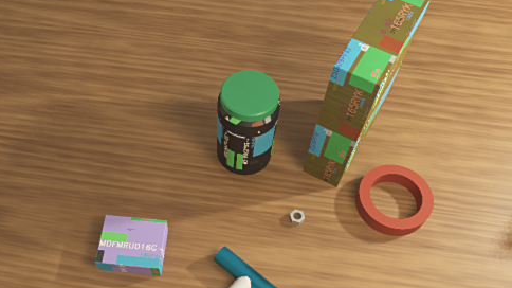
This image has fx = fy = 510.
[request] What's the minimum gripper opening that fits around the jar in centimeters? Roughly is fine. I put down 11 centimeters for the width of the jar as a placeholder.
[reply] 8
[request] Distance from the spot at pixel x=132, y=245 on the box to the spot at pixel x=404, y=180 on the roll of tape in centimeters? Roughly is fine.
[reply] 41
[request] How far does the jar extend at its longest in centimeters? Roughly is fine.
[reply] 16
